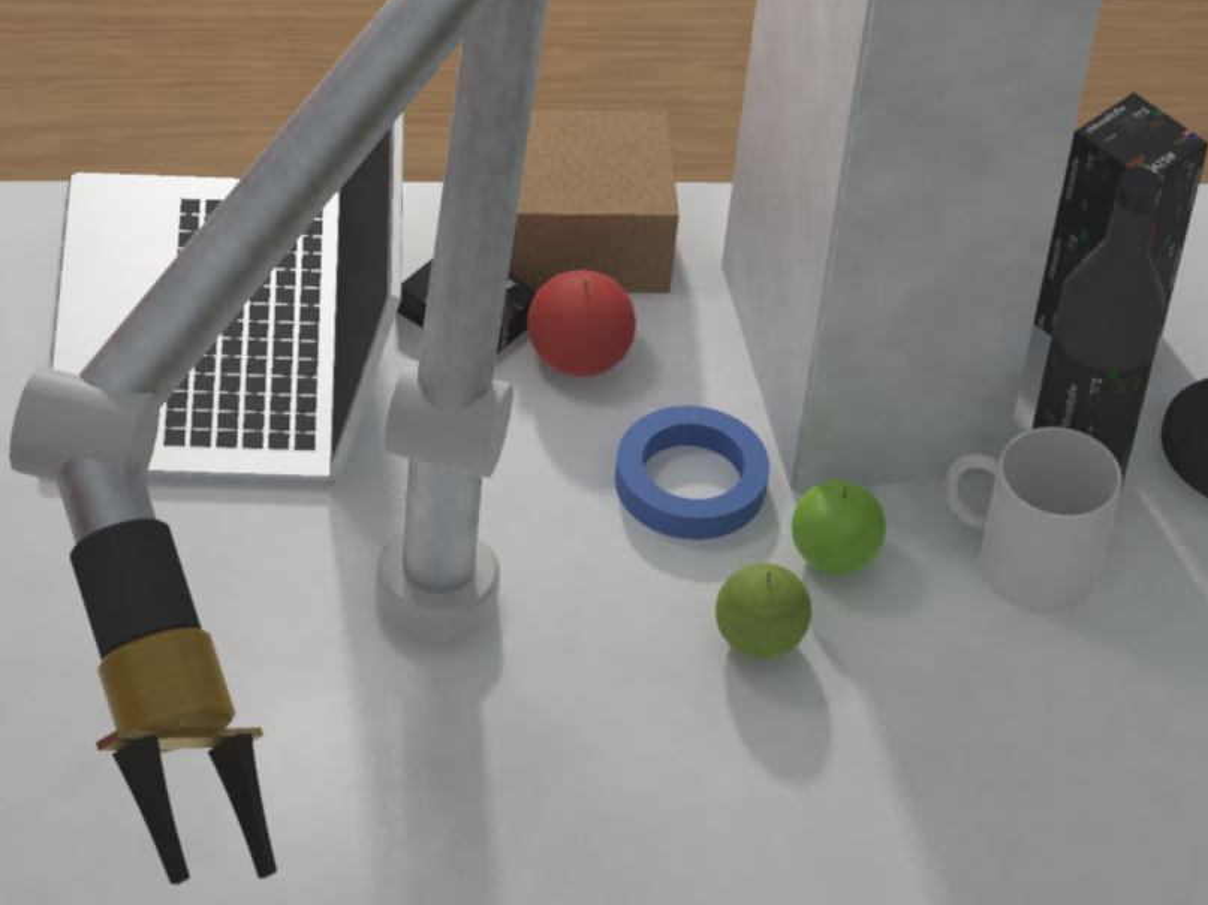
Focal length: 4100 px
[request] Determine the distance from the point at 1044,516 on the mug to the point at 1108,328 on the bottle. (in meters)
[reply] around 0.14 m
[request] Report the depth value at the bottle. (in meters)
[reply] around 2.93 m
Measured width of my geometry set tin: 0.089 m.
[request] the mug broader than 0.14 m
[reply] nope
